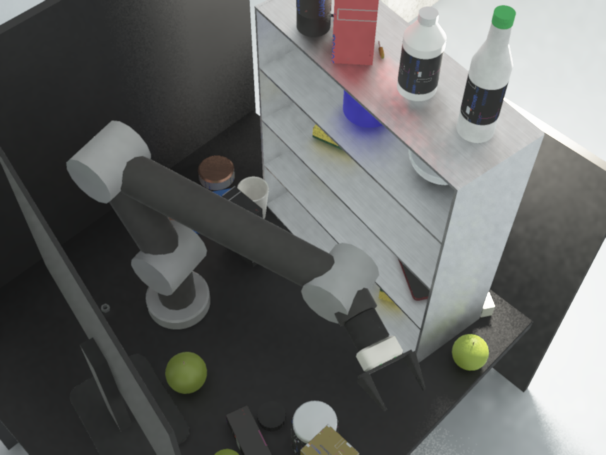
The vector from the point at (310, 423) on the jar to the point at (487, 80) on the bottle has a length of 704 mm.
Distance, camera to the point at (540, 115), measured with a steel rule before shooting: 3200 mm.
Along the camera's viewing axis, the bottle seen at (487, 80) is 1286 mm out.
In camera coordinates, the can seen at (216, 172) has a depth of 2116 mm.
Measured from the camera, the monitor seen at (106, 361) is 1514 mm away.
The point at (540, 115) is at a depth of 3200 mm.
